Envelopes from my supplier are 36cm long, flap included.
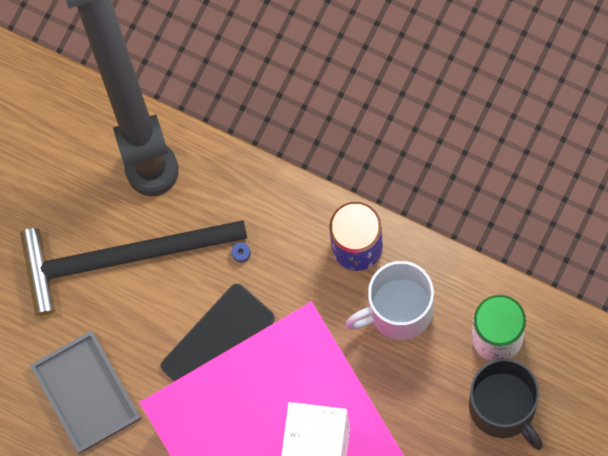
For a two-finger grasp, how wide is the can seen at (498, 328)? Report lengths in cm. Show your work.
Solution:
Depth ≈ 354.2 cm
Edges: (472, 327), (524, 327)
Size in the image = 524 - 472 = 52 px
Focal length ≈ 2840 px
Real size = depth * size in the image / focal length = 354.2 * 52 / 2840 = 6.5 cm
